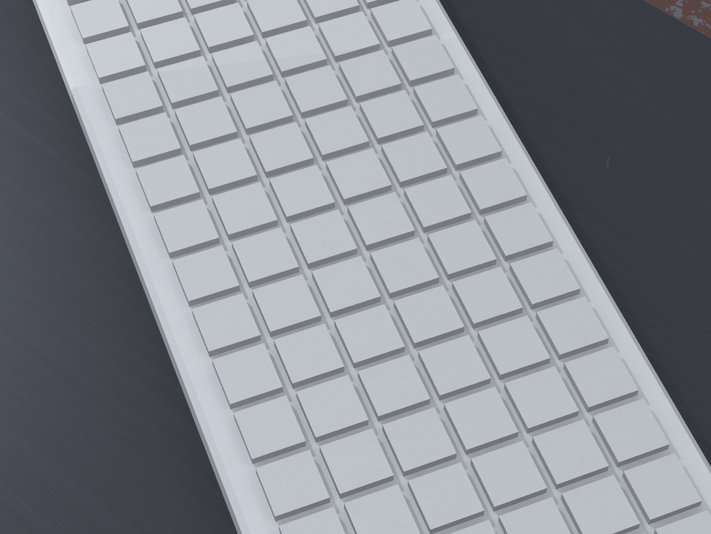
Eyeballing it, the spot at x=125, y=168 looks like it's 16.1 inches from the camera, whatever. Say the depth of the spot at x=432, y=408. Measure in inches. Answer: 18.4
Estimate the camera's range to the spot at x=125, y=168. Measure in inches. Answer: 20.5
